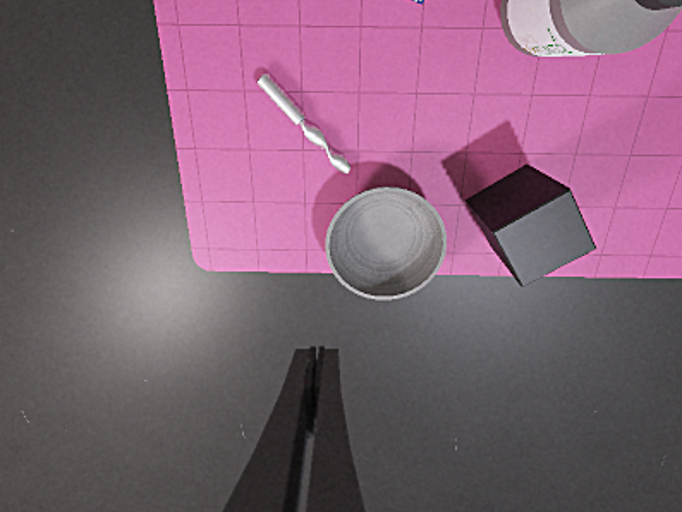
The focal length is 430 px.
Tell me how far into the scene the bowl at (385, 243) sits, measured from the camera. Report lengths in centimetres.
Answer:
~35.6 centimeters
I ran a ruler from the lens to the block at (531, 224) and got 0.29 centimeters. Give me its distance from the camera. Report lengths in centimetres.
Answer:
0.29 centimeters can't be right. It looks like about 27.3 centimeters.
